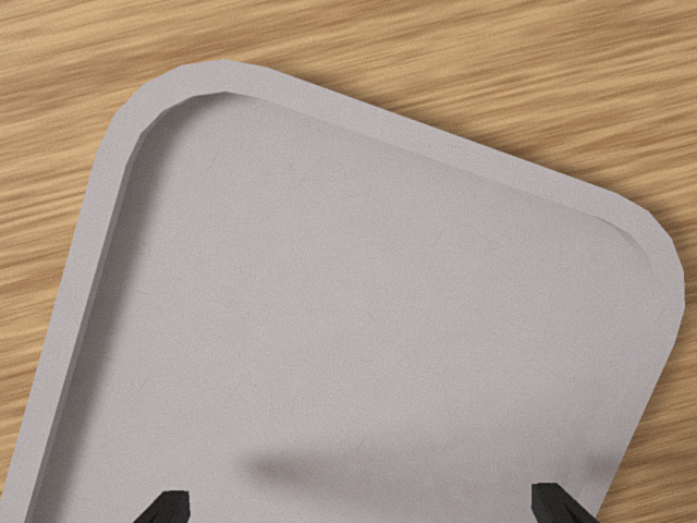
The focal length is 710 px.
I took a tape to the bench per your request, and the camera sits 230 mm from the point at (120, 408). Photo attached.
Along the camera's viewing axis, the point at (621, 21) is 220 mm out.
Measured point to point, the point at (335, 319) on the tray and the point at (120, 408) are 76 mm apart.
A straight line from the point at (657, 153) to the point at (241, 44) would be 137 mm long.
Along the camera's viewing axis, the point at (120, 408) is 230 mm out.
